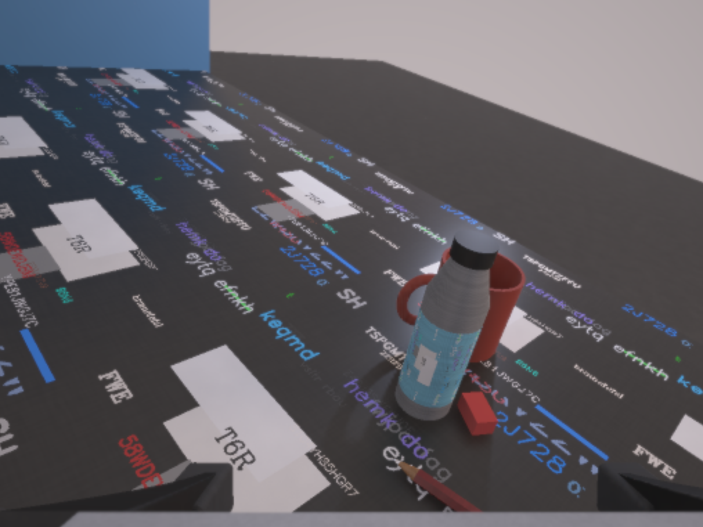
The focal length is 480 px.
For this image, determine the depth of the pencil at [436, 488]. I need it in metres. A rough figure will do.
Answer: 0.3 meters
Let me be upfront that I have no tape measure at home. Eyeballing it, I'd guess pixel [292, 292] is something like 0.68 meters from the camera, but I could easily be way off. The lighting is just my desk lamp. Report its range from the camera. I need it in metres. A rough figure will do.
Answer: 0.48 meters
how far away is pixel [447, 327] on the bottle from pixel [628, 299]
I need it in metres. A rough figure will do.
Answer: 1.96 meters
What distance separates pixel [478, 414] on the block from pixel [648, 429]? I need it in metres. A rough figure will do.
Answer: 0.16 meters
